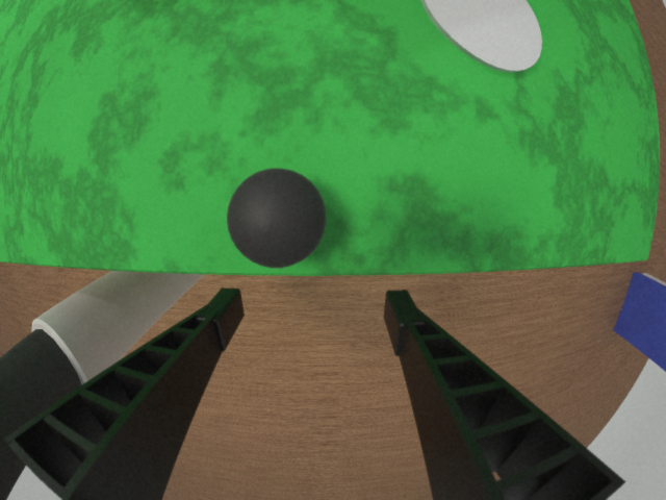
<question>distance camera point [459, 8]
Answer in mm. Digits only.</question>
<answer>88</answer>
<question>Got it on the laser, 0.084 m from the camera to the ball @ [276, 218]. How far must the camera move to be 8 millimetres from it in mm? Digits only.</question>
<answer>76</answer>
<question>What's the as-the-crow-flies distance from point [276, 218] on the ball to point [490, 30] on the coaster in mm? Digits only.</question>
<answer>154</answer>
